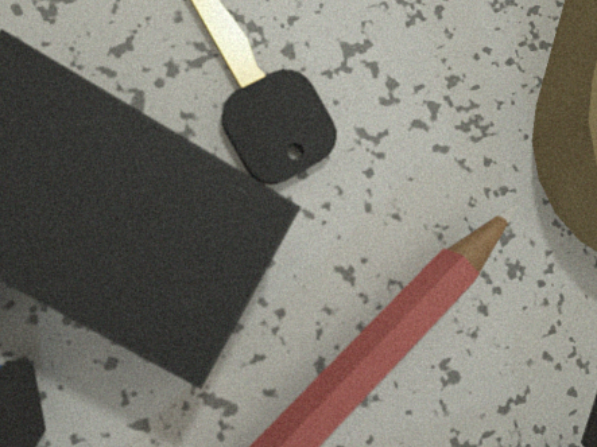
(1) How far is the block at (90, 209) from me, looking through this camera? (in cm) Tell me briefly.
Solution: That's 7.4 cm.
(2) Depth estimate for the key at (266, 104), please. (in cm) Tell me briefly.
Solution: Its depth is about 10.3 cm.
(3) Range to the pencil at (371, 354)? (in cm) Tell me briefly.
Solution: That's 9.5 cm.
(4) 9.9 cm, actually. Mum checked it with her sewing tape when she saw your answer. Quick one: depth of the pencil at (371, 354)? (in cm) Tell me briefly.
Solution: According to the information above, 9.9 cm.
